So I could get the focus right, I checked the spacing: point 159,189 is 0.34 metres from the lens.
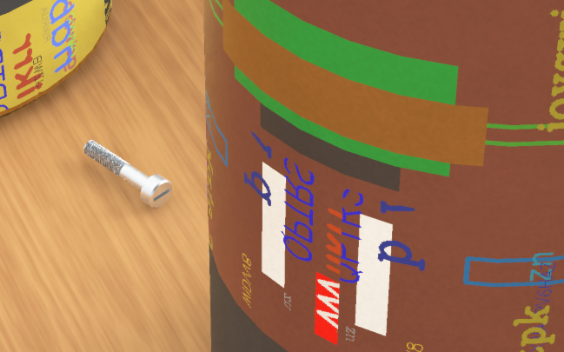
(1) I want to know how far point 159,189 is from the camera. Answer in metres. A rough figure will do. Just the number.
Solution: 0.34
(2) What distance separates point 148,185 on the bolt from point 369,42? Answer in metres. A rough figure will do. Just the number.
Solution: 0.13
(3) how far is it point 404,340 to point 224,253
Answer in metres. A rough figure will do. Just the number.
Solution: 0.03
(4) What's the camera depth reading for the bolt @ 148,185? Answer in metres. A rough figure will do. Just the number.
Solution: 0.34
